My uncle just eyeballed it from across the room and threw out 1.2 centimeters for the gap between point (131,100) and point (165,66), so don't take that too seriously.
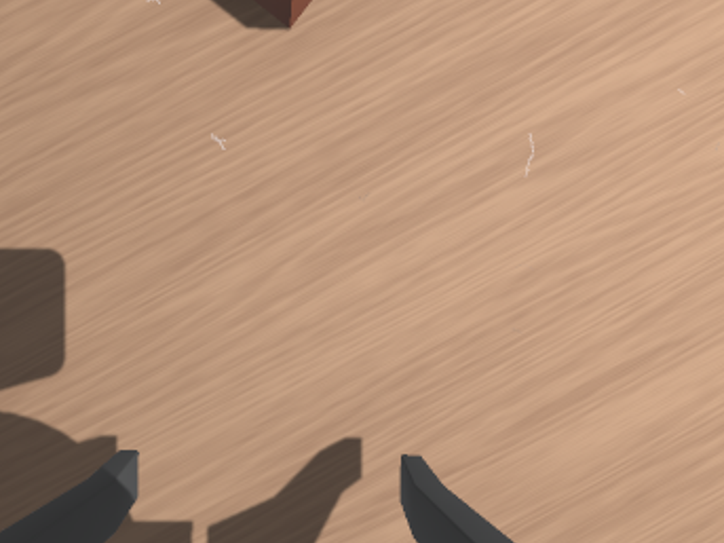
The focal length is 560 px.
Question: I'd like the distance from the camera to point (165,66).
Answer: about 17.8 centimeters

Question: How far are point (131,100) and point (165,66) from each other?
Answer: about 1.6 centimeters

